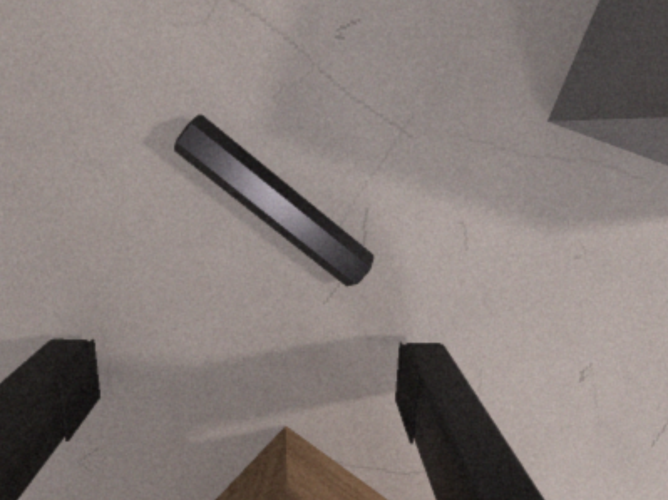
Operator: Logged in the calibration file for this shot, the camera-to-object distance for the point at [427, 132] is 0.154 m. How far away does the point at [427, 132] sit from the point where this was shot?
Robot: 0.154 m
